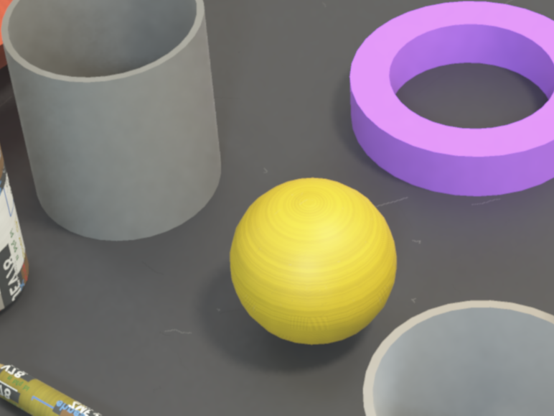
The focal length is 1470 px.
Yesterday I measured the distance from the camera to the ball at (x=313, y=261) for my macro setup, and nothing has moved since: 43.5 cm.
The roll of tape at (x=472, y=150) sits 50 cm from the camera.
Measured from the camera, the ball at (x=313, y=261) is 43.5 cm away.
